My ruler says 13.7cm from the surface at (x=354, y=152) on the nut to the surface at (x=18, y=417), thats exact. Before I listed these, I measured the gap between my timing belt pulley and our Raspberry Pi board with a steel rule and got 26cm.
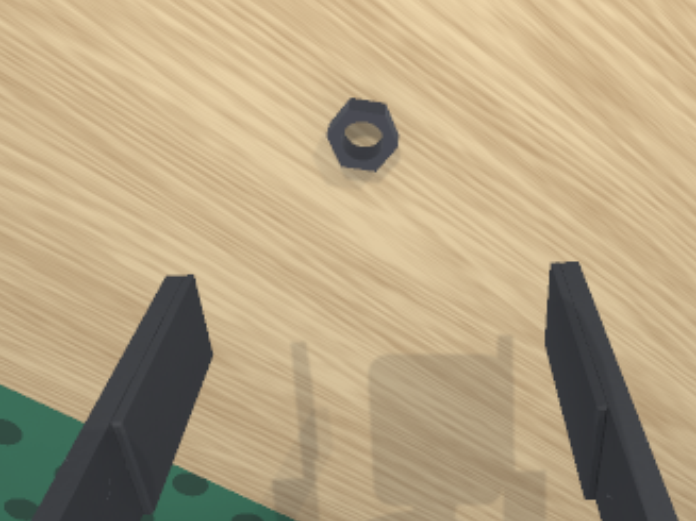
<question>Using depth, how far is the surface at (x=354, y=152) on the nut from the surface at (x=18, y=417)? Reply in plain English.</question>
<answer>You said it's 13.7cm.</answer>
